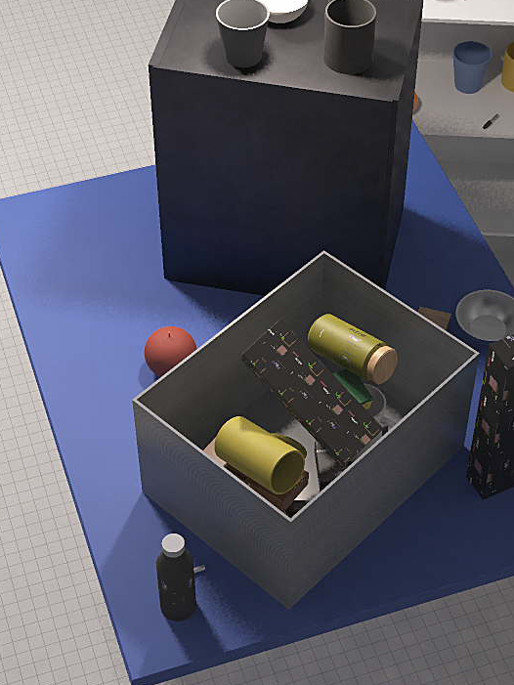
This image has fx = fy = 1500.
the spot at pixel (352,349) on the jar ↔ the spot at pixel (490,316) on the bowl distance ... 0.41 m
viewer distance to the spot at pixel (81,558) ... 3.1 m
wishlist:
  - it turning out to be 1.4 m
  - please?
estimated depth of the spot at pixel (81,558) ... 3.1 m
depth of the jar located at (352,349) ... 2.16 m
